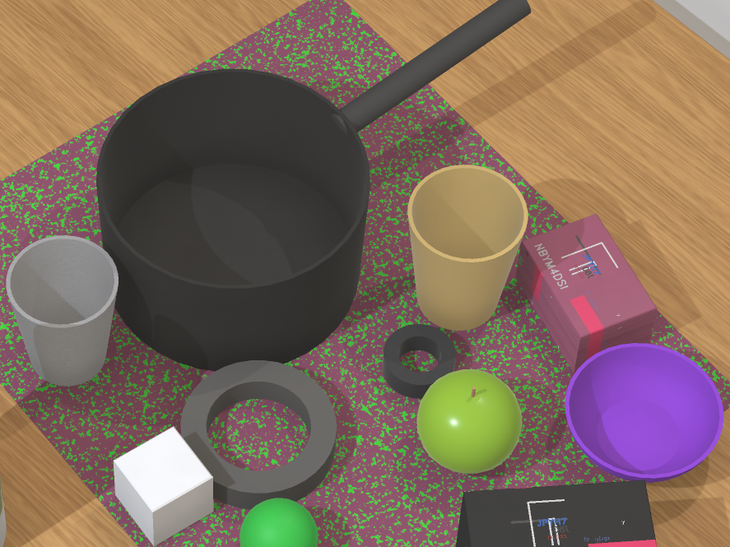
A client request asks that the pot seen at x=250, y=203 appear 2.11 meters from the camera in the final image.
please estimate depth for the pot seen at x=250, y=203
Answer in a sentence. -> The camera depth at the pot seen at x=250, y=203 is 2.18 meters.
